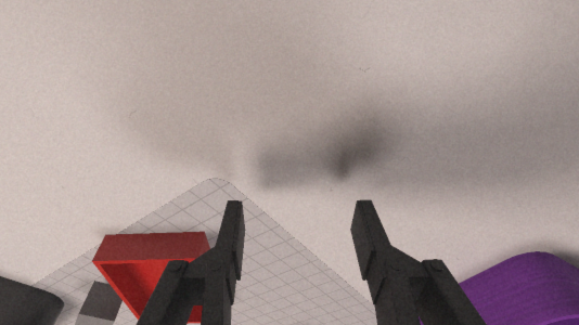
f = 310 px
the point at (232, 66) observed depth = 5 inches.
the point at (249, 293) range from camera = 10 inches.
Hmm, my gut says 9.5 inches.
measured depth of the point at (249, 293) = 10 inches.
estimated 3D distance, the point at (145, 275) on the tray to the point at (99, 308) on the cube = 1.7 inches.
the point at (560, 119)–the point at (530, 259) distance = 4.6 inches.
